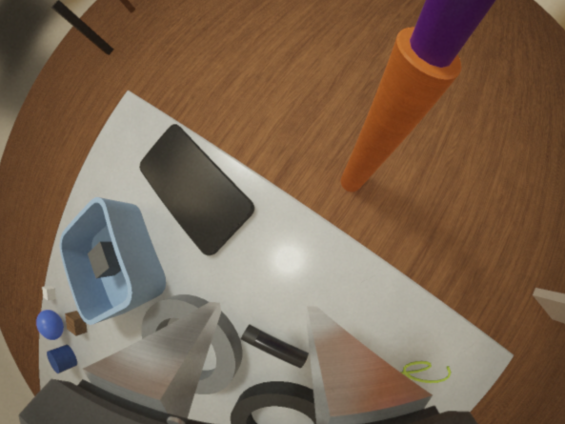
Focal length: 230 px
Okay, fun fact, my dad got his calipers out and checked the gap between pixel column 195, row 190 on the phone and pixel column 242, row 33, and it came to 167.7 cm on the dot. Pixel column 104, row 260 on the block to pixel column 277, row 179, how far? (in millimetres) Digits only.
1005
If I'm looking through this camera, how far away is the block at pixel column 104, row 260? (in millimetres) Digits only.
256
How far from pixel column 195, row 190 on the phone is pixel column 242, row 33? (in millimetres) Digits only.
1677
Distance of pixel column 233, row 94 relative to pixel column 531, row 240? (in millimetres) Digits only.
2219
